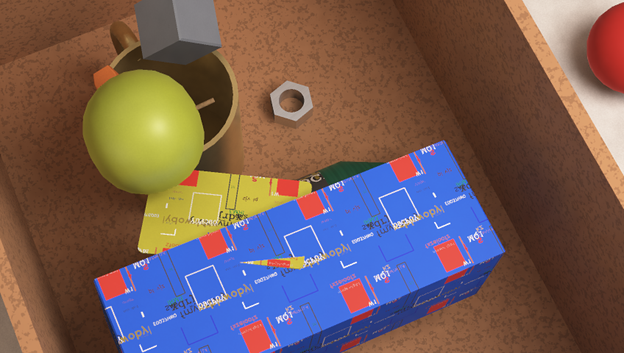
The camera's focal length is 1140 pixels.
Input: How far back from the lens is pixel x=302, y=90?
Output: It's about 29.4 inches away.
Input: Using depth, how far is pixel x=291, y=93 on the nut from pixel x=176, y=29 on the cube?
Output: My estimate is 5.9 inches.
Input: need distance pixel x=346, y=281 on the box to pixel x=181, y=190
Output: approx 4 inches
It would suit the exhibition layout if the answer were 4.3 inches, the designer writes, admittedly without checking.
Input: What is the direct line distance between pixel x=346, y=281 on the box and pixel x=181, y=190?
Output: Just about 4 inches.
